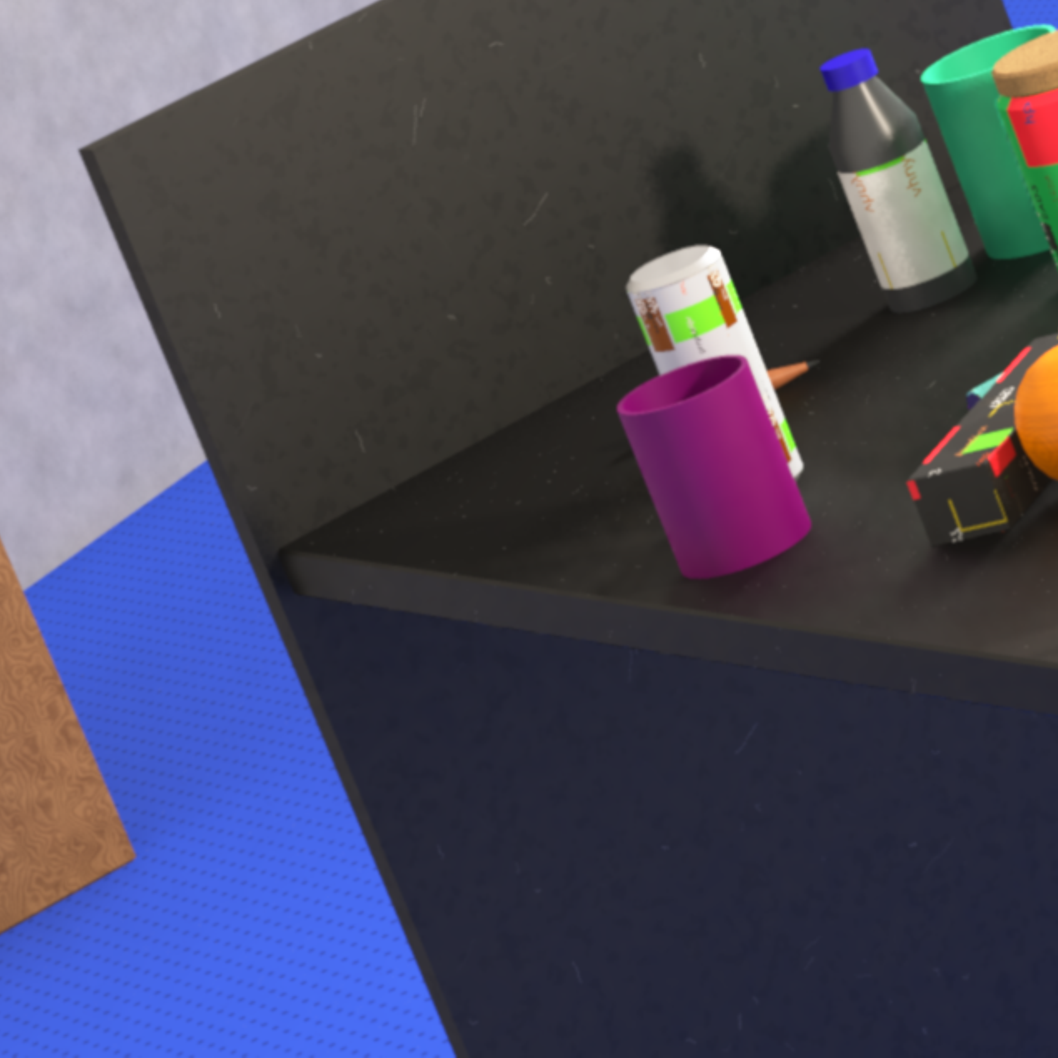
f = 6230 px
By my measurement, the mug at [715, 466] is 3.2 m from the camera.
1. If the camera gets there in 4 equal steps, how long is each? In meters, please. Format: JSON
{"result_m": 0.8}
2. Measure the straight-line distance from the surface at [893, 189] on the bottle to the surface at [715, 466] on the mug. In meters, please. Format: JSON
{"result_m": 0.4}
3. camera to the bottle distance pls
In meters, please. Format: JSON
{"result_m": 3.5}
